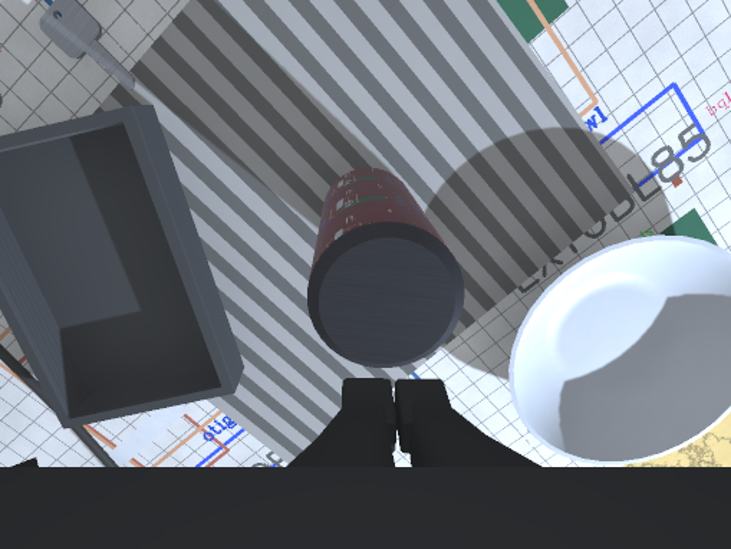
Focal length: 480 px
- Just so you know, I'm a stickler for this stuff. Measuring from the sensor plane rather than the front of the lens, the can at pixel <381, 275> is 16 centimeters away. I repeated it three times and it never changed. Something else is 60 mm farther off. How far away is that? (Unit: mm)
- 220 mm.
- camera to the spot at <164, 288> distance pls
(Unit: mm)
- Roughly 301 mm.
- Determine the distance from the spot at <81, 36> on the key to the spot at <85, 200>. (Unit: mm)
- Roughly 87 mm.
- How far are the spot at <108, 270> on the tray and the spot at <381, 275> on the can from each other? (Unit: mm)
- Roughly 211 mm.
